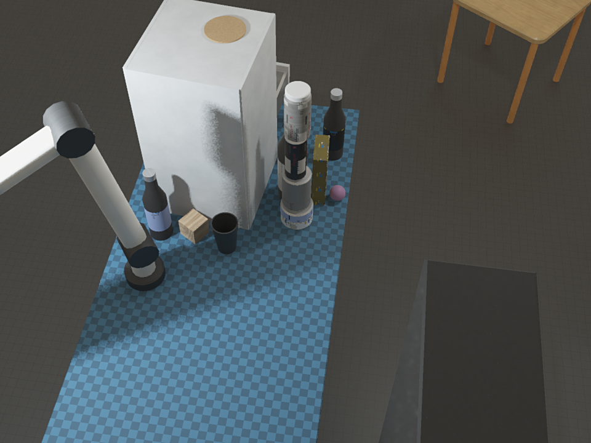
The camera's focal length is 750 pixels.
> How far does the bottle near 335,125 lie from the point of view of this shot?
The depth is 200.9 cm.
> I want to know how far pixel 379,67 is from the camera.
349.8 cm.
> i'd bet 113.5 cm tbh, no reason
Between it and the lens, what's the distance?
About 349.8 cm.
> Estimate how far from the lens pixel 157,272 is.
Around 183.4 cm.
